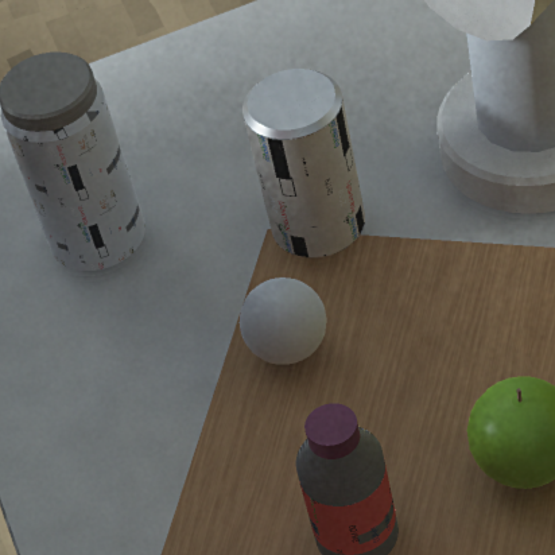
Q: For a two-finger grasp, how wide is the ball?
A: 55 mm
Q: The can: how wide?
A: 64 mm
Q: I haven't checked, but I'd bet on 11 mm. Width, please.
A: 64 mm
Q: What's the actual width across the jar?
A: 67 mm
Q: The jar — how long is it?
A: 156 mm
